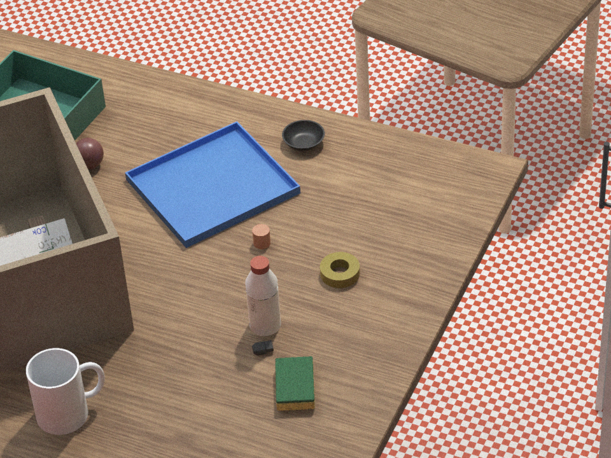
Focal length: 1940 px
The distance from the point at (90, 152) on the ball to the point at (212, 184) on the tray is 0.23 m.
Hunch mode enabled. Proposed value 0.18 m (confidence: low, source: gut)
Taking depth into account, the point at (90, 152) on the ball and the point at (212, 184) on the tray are 0.23 m apart.
